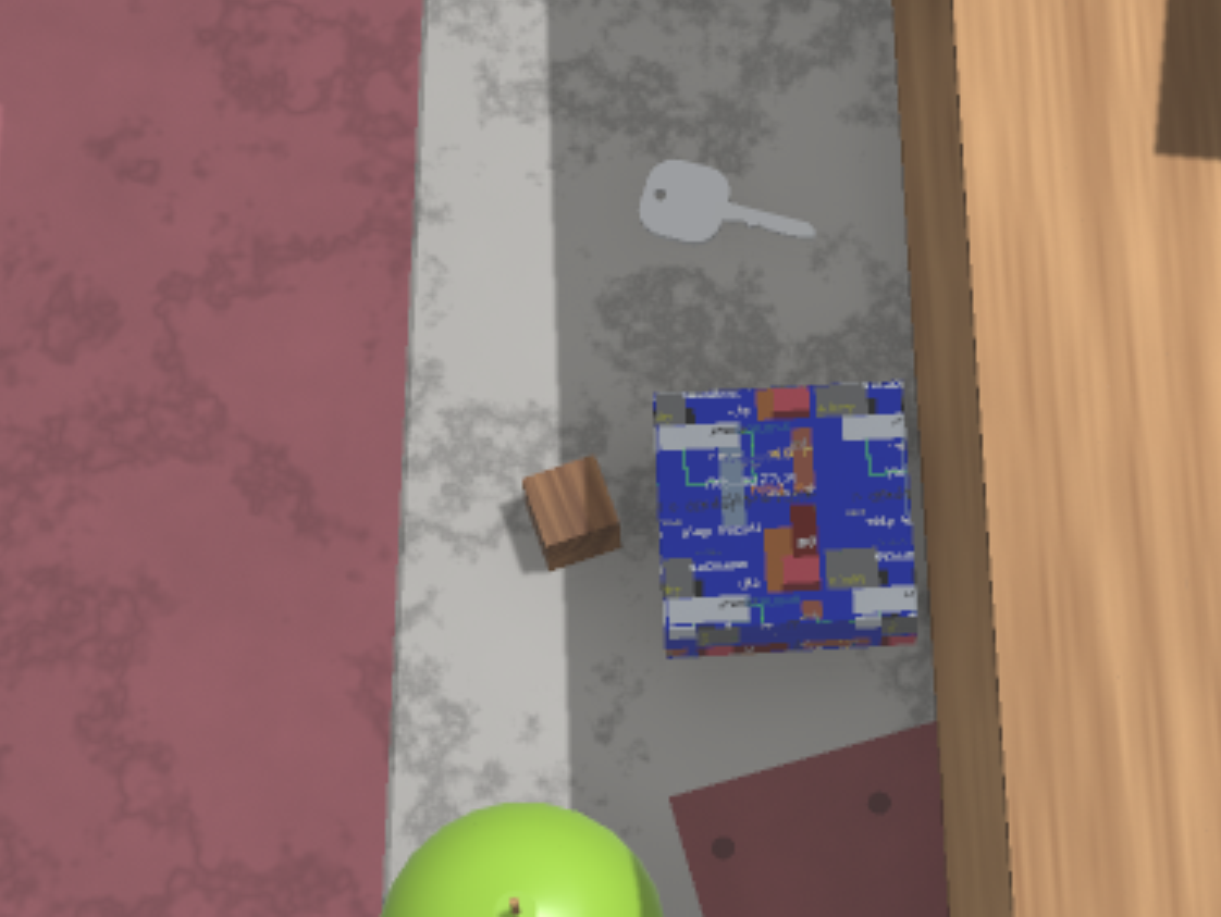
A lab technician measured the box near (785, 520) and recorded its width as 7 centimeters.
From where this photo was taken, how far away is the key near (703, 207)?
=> approx. 147 centimeters
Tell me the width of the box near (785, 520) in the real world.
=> 7 centimeters
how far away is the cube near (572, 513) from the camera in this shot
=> approx. 141 centimeters
